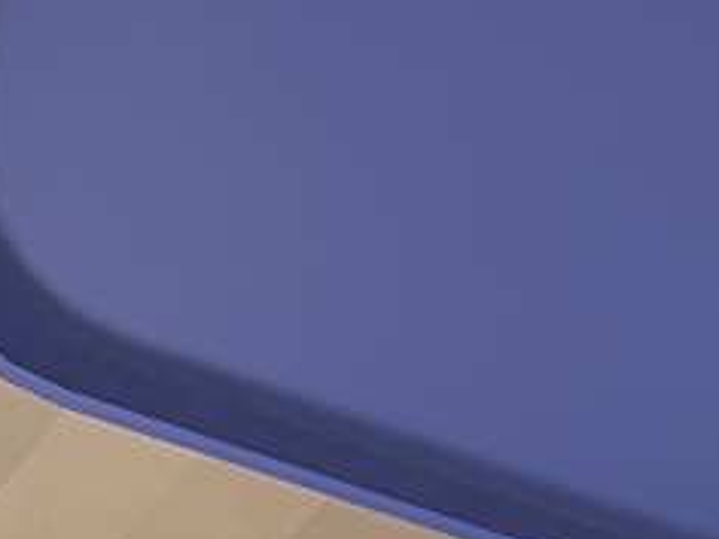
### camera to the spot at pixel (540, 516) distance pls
18.7 cm

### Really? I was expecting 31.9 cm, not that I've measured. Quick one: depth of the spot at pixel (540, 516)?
18.7 cm

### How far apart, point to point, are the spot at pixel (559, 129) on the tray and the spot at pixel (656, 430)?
6.1 cm

